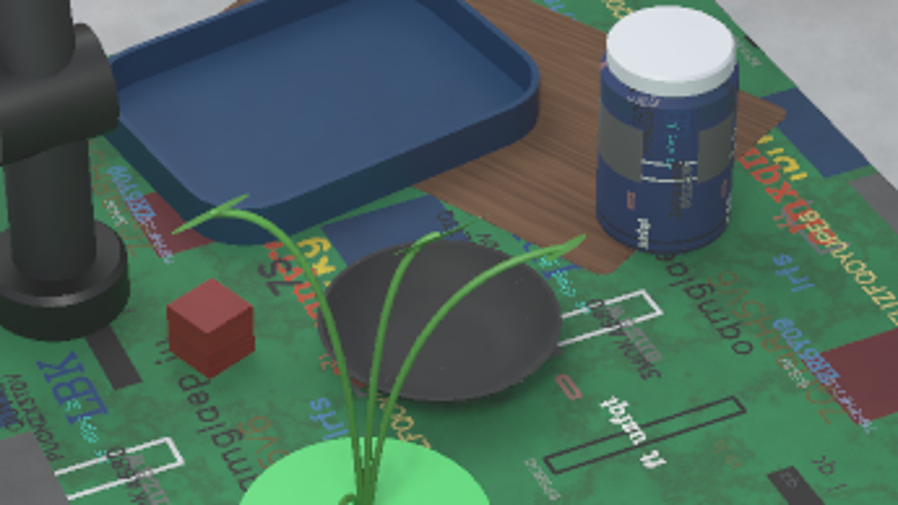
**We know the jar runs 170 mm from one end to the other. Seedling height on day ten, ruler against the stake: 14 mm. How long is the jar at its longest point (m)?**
0.17

